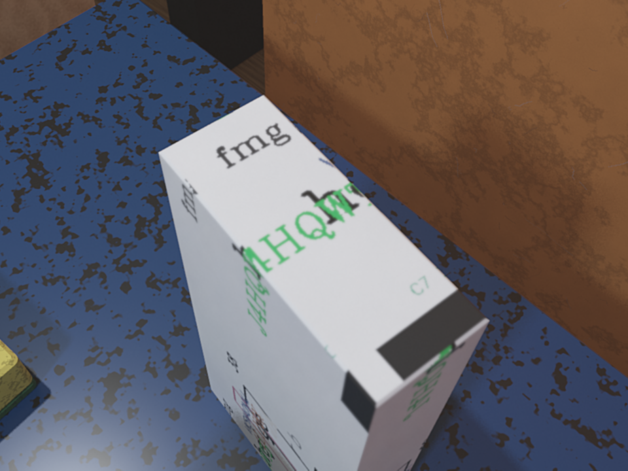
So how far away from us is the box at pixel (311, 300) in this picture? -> 0.183 m
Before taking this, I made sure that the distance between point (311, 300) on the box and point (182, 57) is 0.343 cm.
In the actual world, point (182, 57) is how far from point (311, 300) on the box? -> I think there's been a mix-up: it looks like 0.343 m, not 0.343 cm.
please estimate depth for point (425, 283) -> 0.187 m
